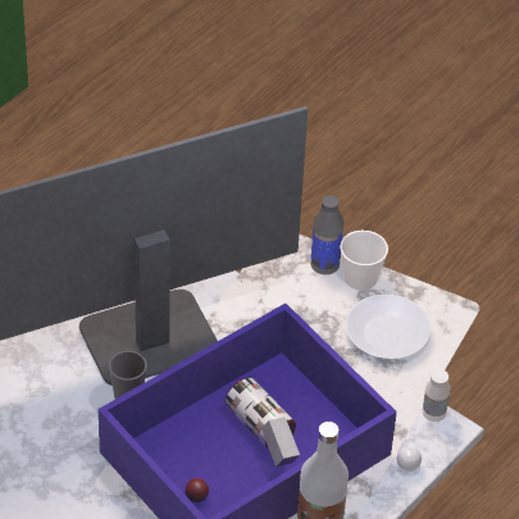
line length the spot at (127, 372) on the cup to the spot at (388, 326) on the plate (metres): 0.49
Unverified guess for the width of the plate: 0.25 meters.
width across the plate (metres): 0.15
